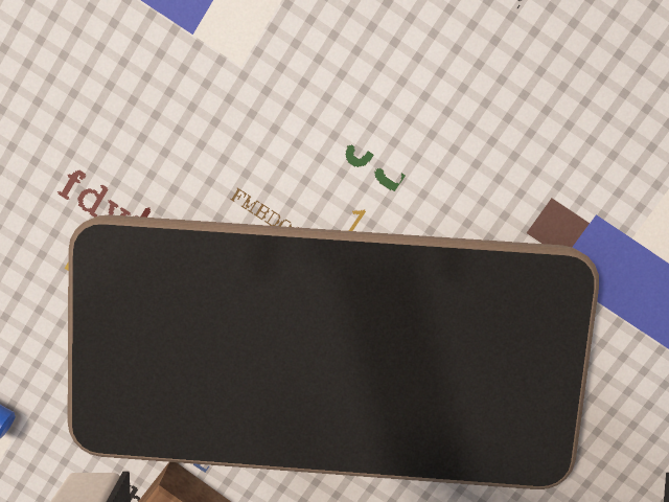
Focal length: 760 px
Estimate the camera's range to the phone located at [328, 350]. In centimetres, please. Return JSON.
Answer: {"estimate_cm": 23.3}
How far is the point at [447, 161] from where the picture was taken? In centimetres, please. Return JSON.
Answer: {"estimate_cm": 23.1}
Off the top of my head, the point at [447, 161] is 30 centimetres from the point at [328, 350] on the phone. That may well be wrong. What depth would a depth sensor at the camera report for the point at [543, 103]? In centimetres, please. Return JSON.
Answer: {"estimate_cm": 22.8}
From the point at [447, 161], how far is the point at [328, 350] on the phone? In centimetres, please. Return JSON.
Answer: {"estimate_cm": 6.8}
